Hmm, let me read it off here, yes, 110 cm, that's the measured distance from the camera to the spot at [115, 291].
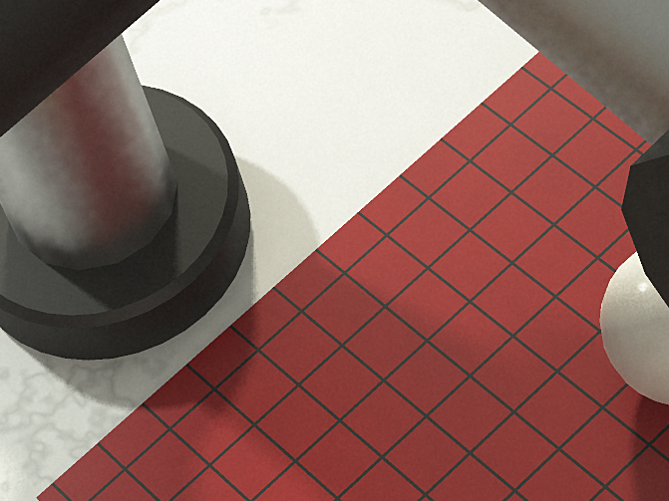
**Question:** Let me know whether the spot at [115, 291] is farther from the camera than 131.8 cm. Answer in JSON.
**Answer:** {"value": false}

